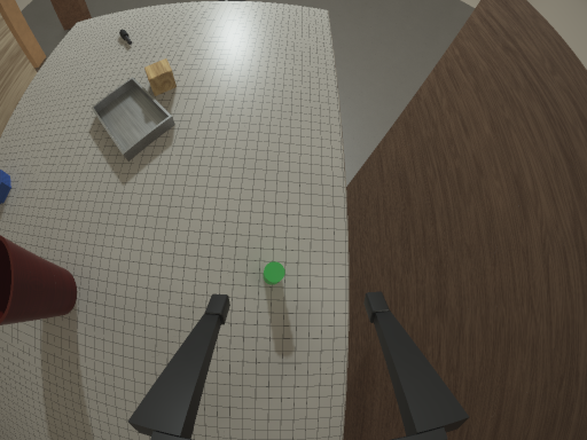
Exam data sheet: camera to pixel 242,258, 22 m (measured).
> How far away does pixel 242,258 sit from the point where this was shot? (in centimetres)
Roughly 22 cm. The 22 m figure must have the wrong number or unit.
